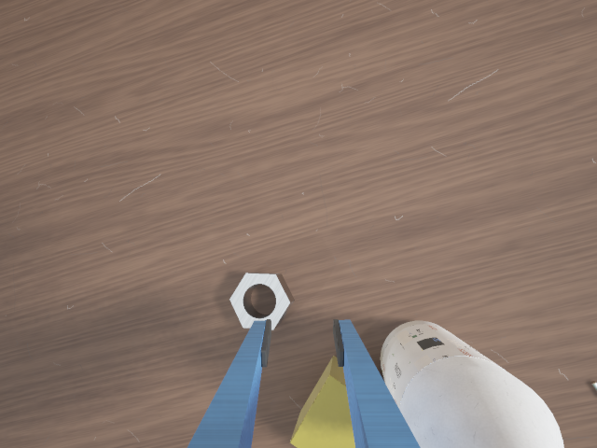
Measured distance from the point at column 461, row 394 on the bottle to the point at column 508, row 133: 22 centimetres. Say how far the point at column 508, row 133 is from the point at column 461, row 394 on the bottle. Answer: 22 centimetres
